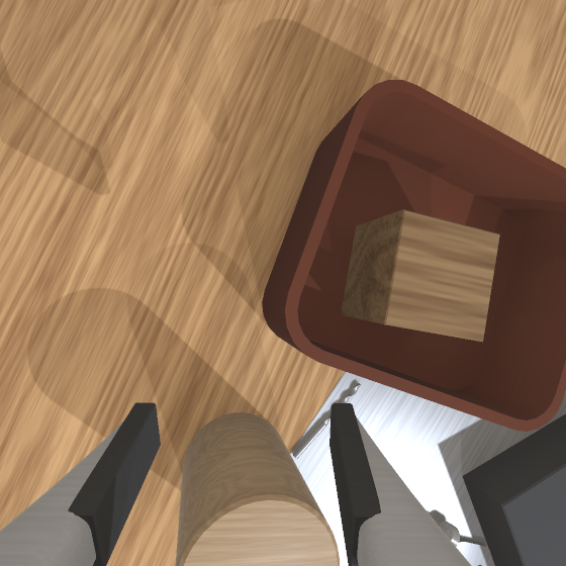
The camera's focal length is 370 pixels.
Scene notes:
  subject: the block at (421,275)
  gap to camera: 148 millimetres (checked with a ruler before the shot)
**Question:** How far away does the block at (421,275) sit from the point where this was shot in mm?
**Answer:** 148 millimetres.

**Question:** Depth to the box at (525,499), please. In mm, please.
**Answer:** 184 millimetres.

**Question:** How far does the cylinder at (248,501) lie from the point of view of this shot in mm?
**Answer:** 108 millimetres.

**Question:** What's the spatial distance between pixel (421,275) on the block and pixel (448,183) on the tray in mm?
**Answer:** 84 millimetres.

